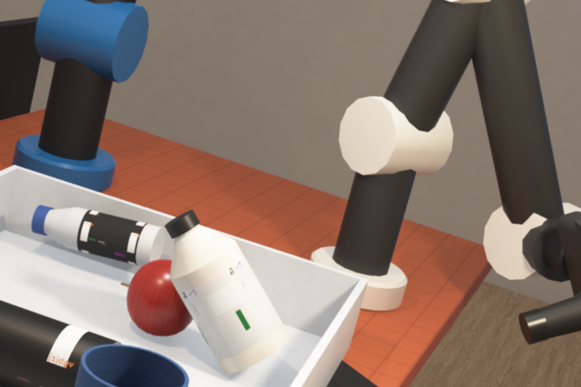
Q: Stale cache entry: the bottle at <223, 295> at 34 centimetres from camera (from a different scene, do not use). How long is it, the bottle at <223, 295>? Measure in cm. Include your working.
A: Distance from the camera ≈ 117.4 cm
Endpoints: (177, 216), (260, 360)
Span in pixels = √((260 - 177)² + (360 - 216)²) = 166 px
Focal length ≈ 1310 px
True span = distance from the camera × span in pixels / focal length = 117.4 × 166 / 1310 = 14.9 cm
